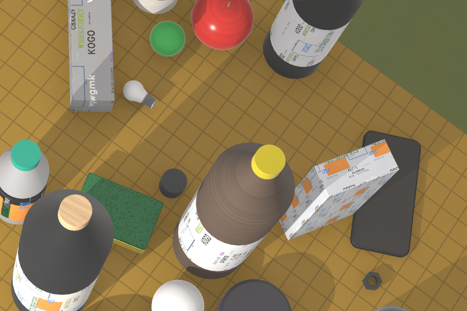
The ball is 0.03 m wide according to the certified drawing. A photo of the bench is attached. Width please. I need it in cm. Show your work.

True span ≈ 3.0 cm (as stated)
Answer: 3.0 cm
